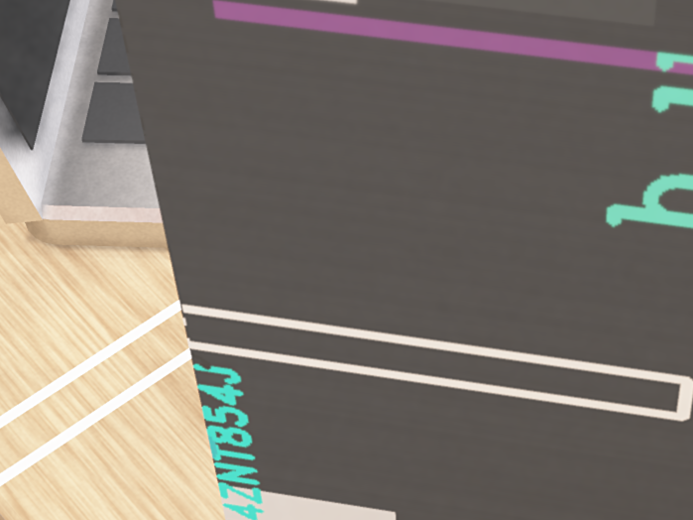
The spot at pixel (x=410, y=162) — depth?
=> 225 millimeters.
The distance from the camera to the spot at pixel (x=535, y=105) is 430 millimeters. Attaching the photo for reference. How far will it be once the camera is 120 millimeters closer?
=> 310 millimeters.
